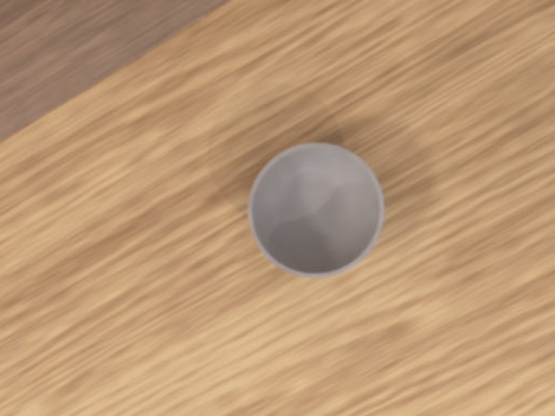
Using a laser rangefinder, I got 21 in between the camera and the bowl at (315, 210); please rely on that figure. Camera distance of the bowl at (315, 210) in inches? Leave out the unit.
21

